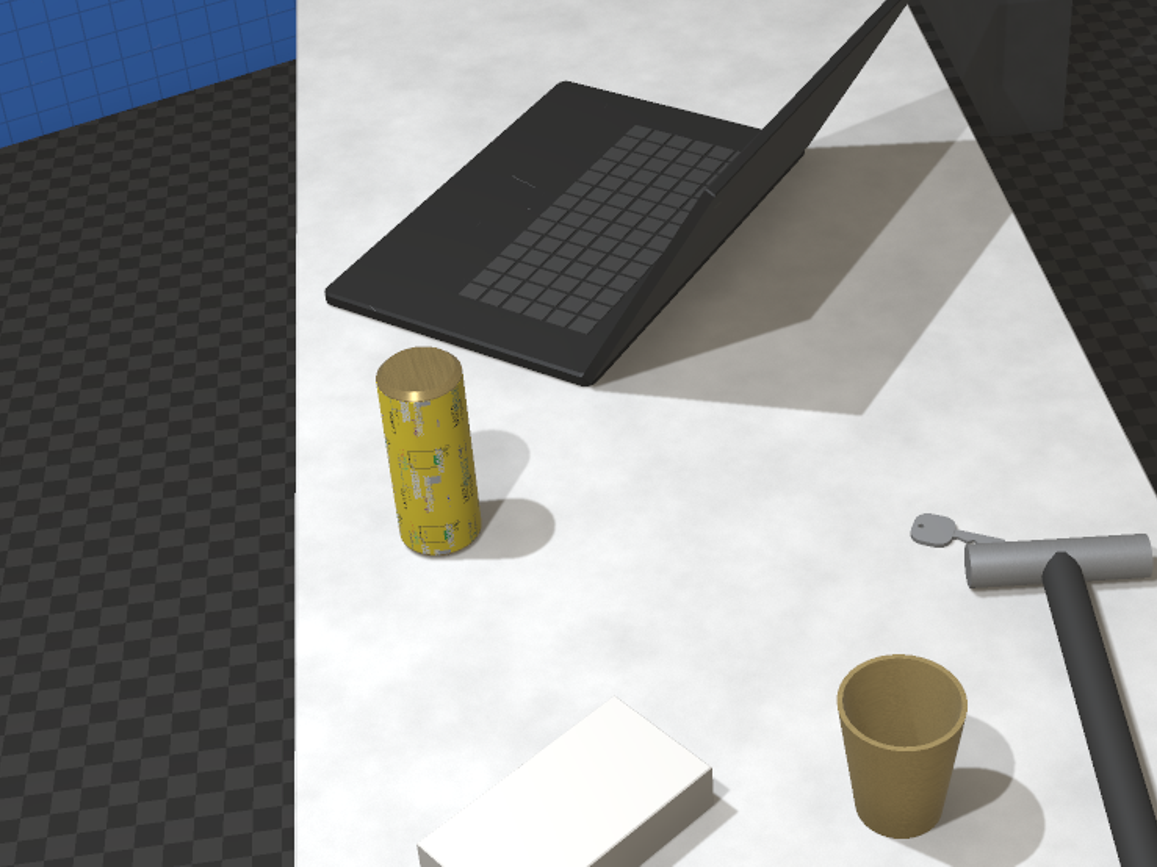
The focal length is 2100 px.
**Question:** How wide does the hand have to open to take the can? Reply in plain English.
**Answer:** The can measures 0.051 m across.

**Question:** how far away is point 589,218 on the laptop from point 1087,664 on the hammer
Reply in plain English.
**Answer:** The 3D distance between point 1087,664 on the hammer and point 589,218 on the laptop comes to 0.579 m.

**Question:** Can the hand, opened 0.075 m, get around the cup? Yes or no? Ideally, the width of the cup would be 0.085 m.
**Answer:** Yes

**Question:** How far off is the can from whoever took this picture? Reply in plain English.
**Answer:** The can sits 1.281 m from the camera.

